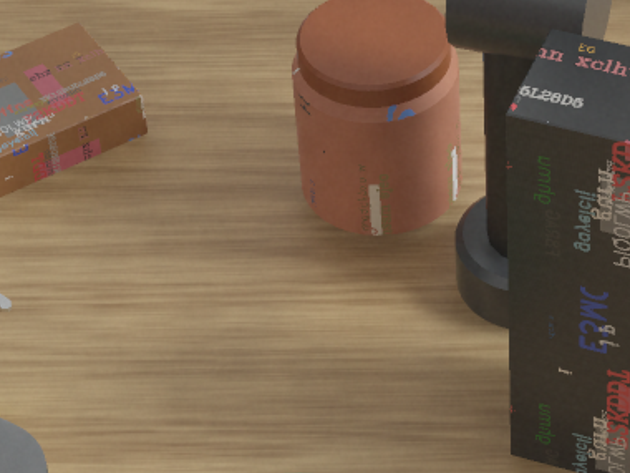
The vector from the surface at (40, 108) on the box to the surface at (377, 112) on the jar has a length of 203 mm.
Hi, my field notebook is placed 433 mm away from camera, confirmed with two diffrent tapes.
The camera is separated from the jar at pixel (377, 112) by 1306 mm.
